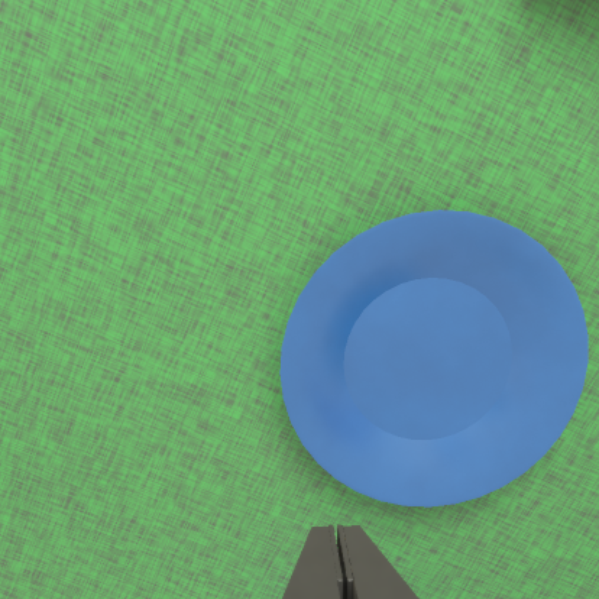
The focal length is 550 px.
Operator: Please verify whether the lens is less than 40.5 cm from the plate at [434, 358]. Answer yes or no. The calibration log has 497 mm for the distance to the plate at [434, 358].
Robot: No
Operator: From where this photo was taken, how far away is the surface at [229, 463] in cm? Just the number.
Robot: 51.1
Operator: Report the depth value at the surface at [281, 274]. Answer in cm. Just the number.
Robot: 48.4
